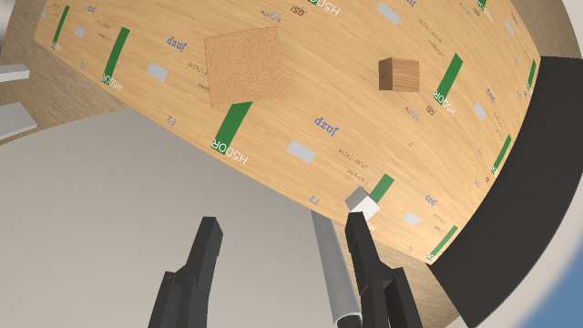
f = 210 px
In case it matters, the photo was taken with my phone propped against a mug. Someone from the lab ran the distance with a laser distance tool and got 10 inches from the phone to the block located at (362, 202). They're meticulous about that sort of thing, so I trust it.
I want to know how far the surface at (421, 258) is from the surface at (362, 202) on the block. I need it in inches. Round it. Between the surface at (362, 202) on the block and the surface at (421, 258), the distance is 9 inches.
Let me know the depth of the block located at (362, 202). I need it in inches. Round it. Along the camera's viewing axis, the block located at (362, 202) is 10 inches out.
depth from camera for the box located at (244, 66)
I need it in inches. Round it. The range from the camera to the box located at (244, 66) is 8 inches.
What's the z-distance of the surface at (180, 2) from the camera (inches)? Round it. The camera sees the surface at (180, 2) at a depth of 8 inches.
